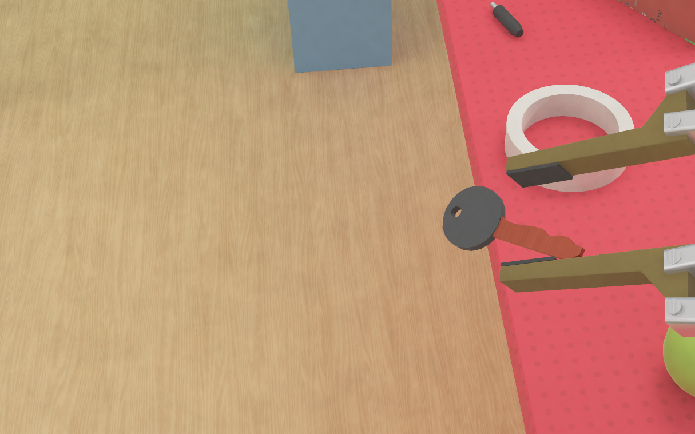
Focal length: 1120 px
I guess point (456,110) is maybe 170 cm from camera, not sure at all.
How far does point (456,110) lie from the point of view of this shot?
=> 225 cm
